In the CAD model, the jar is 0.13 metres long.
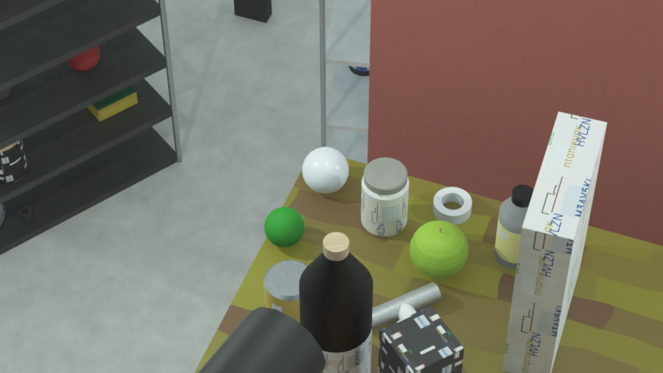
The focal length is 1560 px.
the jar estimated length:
0.13 metres
